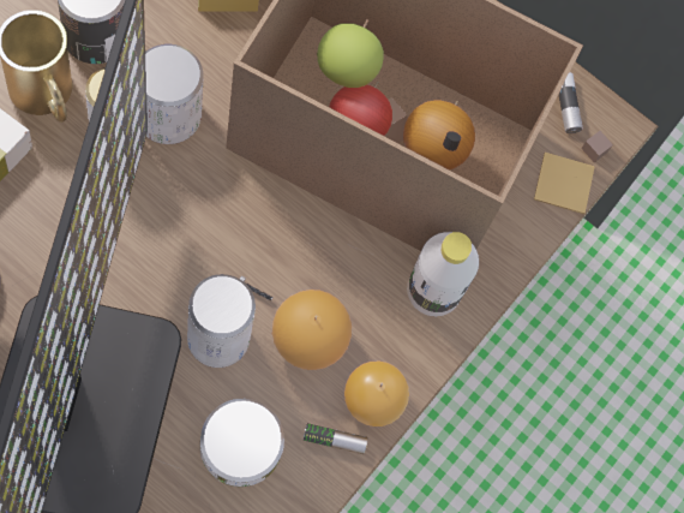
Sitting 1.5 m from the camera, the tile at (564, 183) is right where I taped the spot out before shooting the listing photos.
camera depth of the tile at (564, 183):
1.5 m
